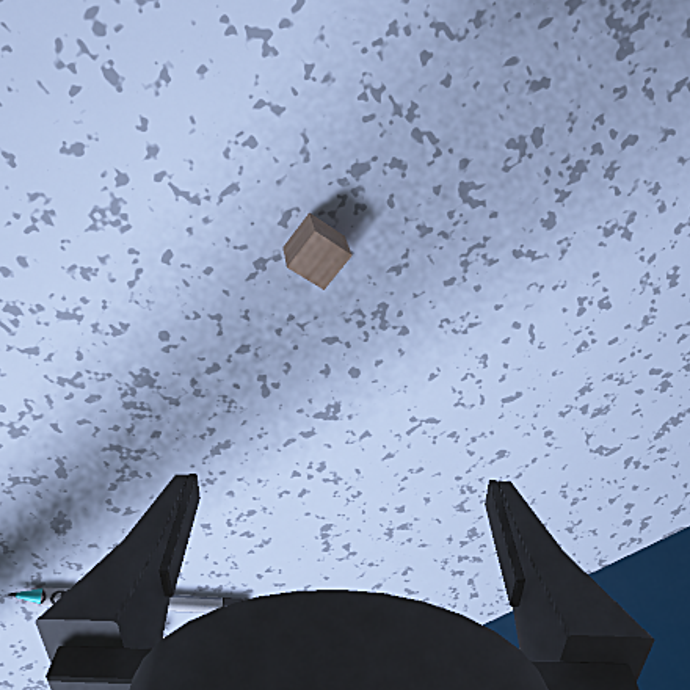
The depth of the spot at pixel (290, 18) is 8.8 inches.
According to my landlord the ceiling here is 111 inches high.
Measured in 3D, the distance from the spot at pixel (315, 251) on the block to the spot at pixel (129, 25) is 4.1 inches.
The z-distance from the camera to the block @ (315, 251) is 10 inches.
